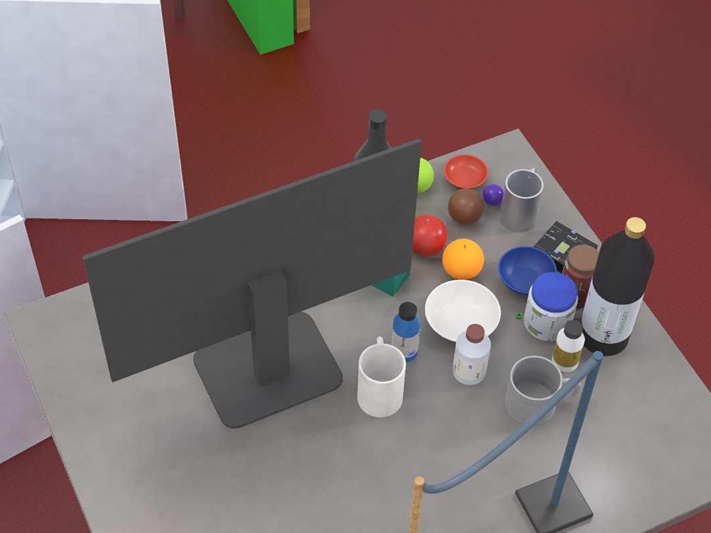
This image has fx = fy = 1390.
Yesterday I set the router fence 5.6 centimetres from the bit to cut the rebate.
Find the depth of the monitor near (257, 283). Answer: about 213 centimetres
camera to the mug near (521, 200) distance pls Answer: about 247 centimetres
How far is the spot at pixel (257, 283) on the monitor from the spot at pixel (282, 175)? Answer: about 133 centimetres
